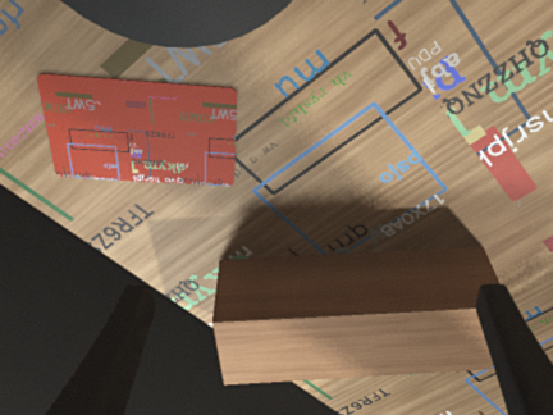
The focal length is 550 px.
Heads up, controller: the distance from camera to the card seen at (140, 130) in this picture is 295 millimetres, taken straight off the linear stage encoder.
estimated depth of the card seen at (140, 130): 295 millimetres
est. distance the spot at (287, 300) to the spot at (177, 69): 142 millimetres
